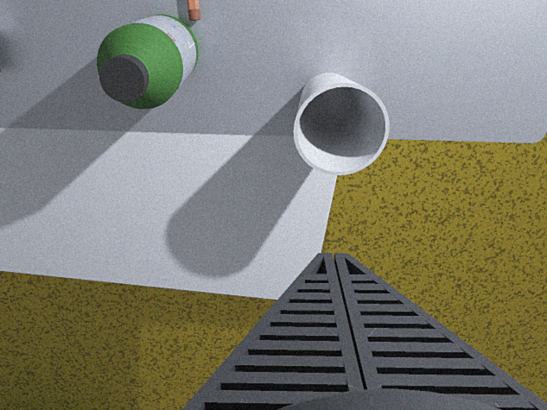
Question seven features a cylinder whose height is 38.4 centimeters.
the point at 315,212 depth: 51.2 centimeters
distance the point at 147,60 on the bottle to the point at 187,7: 12.4 centimeters
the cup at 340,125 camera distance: 45.2 centimeters
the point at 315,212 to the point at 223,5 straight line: 23.2 centimeters
